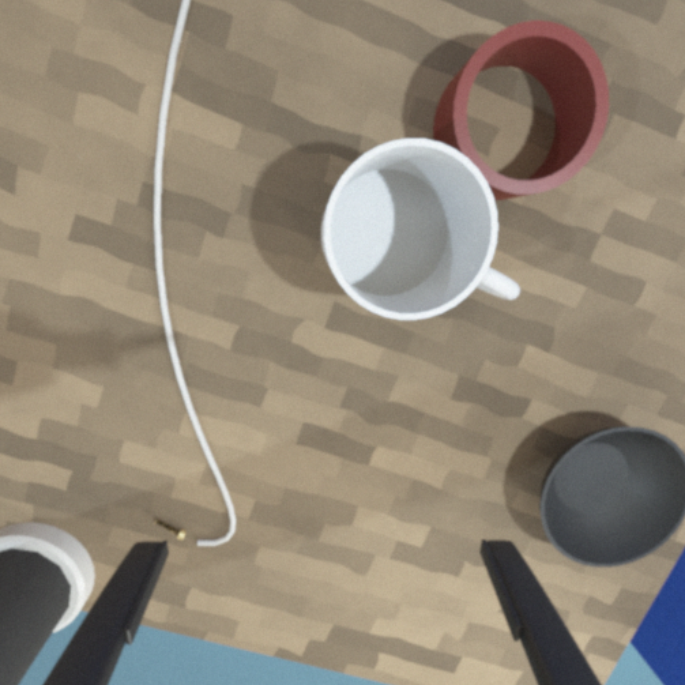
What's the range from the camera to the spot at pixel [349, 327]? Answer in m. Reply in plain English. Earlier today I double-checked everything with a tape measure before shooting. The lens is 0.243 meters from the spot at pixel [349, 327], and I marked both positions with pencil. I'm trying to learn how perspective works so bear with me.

The spot at pixel [349, 327] is at a depth of 0.243 meters.

